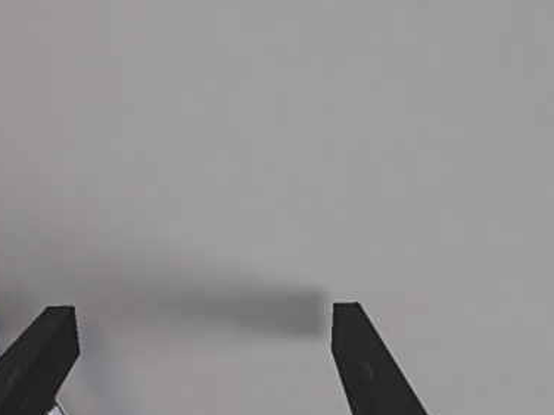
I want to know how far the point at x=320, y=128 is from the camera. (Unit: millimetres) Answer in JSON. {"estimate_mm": 130}
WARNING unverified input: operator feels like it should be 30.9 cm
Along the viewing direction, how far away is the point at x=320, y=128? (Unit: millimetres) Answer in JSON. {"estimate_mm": 130}
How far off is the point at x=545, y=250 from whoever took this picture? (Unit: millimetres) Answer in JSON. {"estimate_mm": 137}
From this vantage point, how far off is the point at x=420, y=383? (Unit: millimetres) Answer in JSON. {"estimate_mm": 144}
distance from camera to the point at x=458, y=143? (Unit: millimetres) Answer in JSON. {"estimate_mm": 131}
